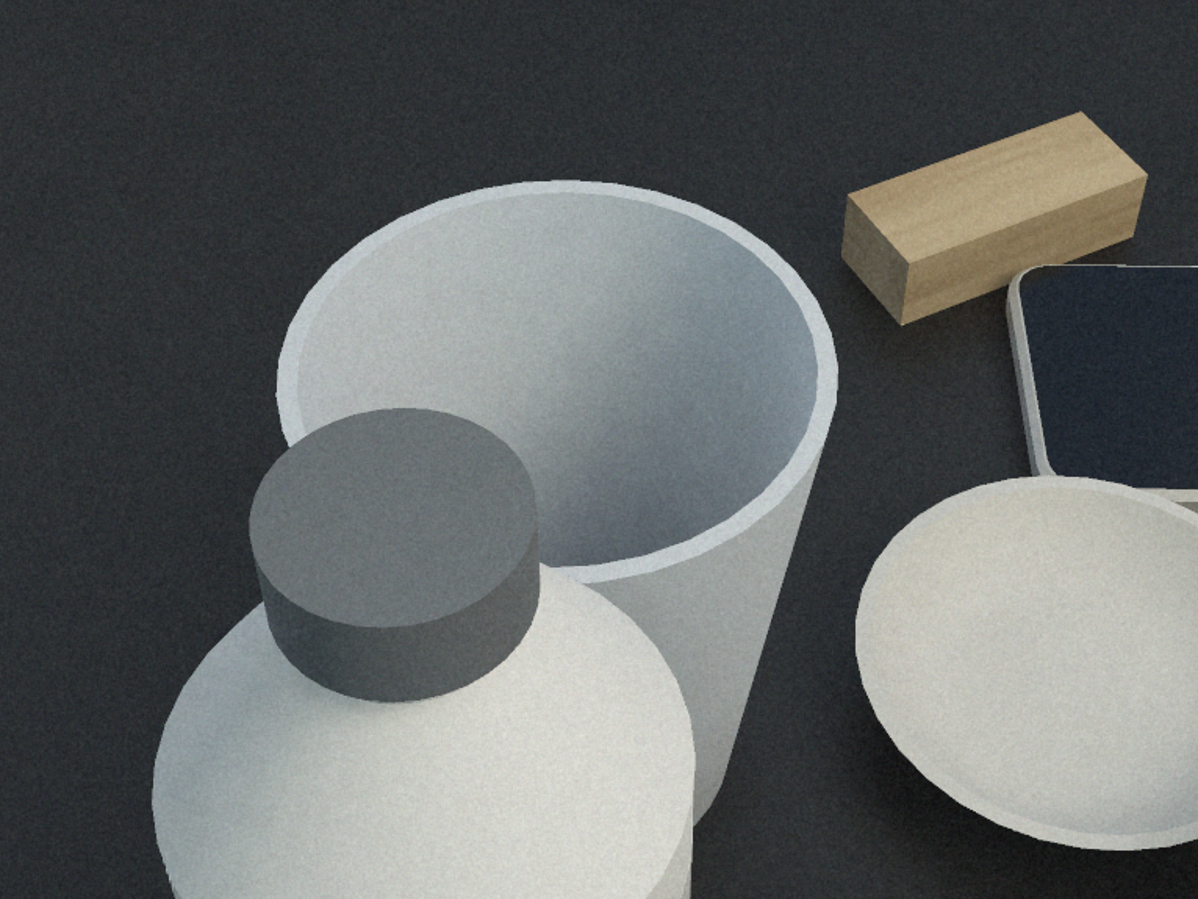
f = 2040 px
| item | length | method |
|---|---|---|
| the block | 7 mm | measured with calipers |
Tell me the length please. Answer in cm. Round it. Roughly 7 centimetres. The 7 mm figure must have the wrong number or unit.
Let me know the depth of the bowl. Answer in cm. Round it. Roughly 39 centimetres.
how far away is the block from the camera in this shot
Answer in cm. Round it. 45 centimetres, roughly.
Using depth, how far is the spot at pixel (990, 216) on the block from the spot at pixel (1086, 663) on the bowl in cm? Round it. Around 11 centimetres.
